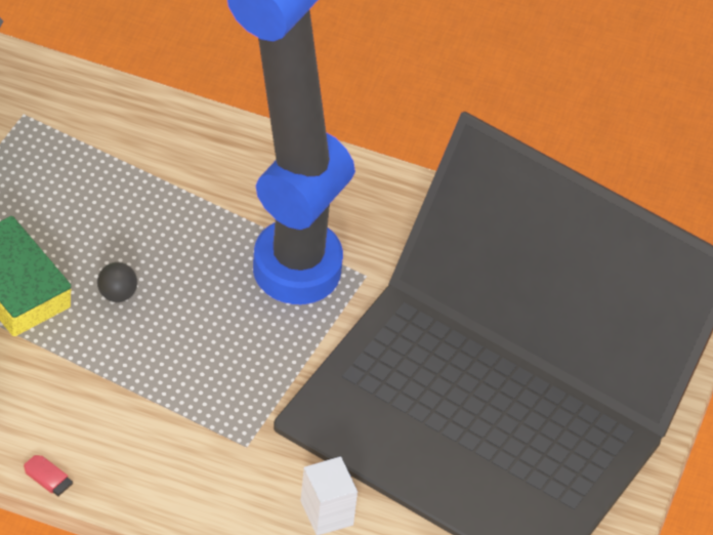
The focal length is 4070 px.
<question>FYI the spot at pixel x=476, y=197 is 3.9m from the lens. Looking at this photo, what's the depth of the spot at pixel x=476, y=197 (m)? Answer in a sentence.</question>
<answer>You said it's 3.9m.</answer>
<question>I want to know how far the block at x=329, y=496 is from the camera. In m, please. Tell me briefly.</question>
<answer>3.7m.</answer>
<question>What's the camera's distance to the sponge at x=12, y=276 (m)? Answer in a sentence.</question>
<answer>The camera is 3.9m from the sponge at x=12, y=276.</answer>
